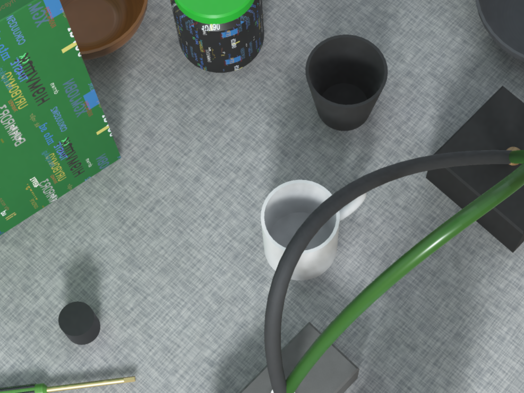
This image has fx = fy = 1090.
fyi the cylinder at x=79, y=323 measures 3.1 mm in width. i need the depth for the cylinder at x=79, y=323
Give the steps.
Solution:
3.1 mm can't be right, so I'll go by the picture.
Real size ≈ 3.1 cm
Edges: (65, 334), (93, 312)
Size in the image = √((93 − 65)² + (334 − 312)²) = 36 px
Distance from the camera = focal length × real size / size in the image = 1090 × 3.1 / 36 = 93.9 cm
